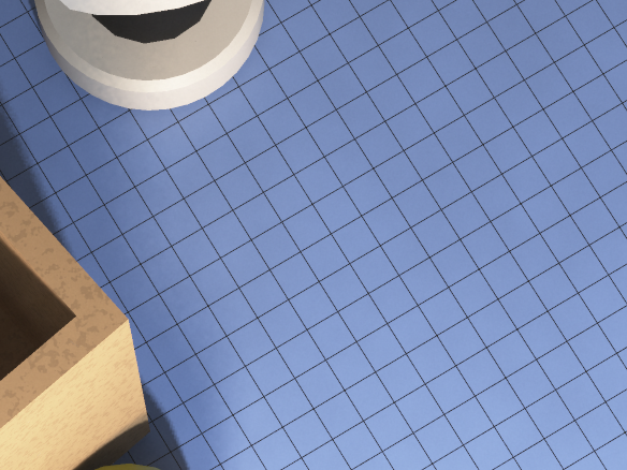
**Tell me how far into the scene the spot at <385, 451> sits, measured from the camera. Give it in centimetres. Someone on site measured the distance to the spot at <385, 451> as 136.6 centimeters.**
I'll go with the given 136.6 centimeters.

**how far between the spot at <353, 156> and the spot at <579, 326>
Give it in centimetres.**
I get 12 centimeters.

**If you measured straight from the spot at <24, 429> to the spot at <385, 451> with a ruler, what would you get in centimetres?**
It comes to 23.4 centimeters.

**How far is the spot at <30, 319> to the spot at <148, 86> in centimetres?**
I get 12.4 centimeters.

